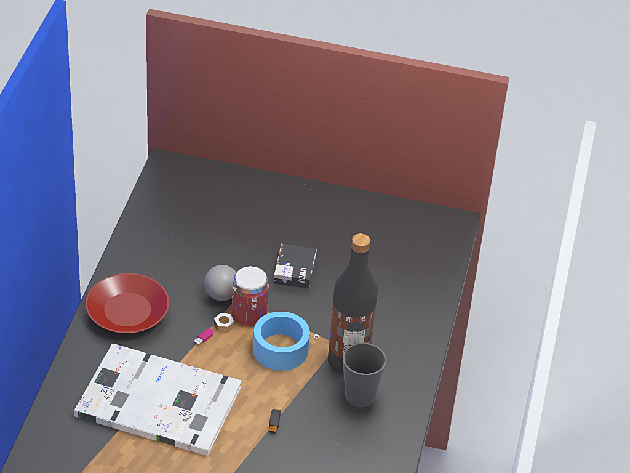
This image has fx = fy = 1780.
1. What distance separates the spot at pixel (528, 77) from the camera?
around 5.03m
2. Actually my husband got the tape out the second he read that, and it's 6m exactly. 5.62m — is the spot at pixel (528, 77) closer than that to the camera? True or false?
false
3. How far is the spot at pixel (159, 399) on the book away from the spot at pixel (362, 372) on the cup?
around 0.43m
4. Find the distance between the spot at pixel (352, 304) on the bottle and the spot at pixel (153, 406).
around 0.47m
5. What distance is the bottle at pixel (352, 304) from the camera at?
around 3.66m
